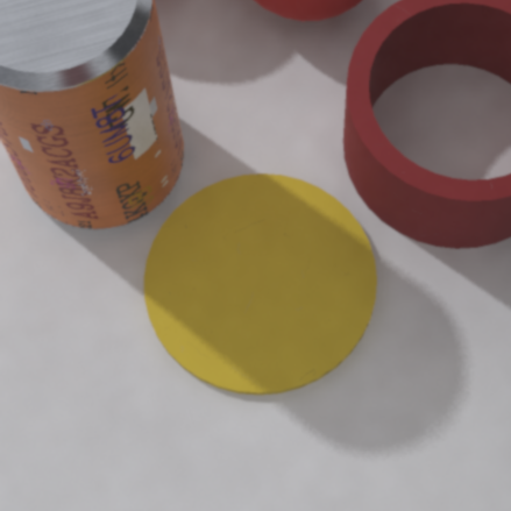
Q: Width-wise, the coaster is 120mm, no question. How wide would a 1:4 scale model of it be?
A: 30mm
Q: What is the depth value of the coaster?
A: 650mm
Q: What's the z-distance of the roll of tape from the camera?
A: 686mm
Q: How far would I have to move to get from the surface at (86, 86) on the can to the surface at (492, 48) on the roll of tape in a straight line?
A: 250mm
